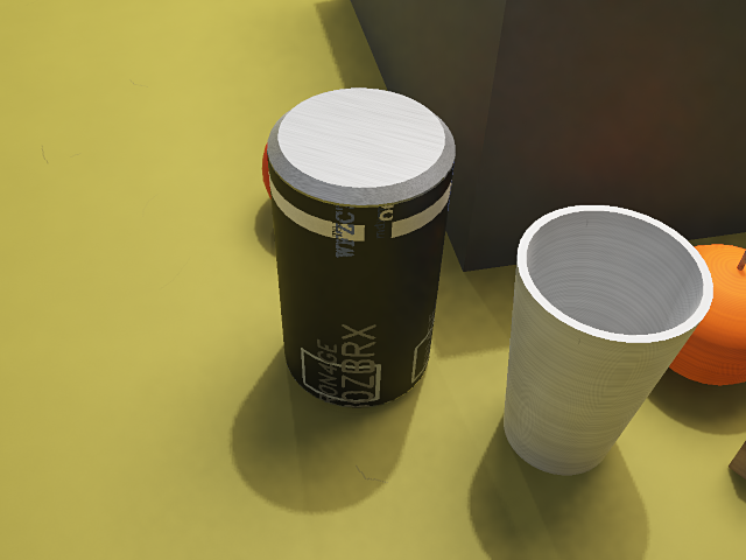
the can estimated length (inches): 5.2
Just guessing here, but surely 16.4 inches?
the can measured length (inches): 5.2
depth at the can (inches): 10.3
